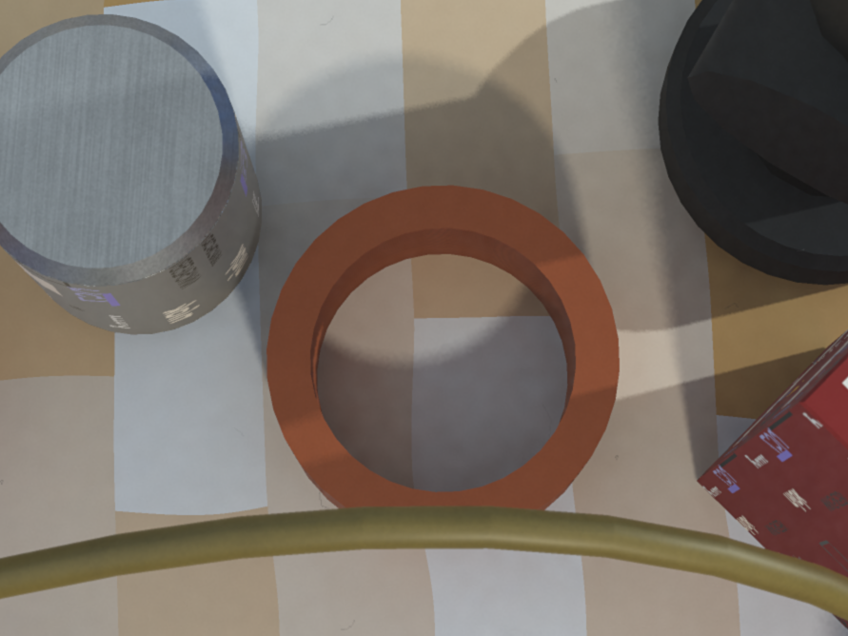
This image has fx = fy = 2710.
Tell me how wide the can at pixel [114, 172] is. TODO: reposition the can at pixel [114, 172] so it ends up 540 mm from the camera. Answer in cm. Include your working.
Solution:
Distance from the camera ~ 72.1 cm
Opposite edges: (22, 267), (217, 76)
Span in pixels = sqrt((217 - 22)**2 + (267 - 76)**2) = 273 px
Physical span = distance from the camera * span in pixels / focal length = 72.1 * 273 / 2710 = 7.3 cm
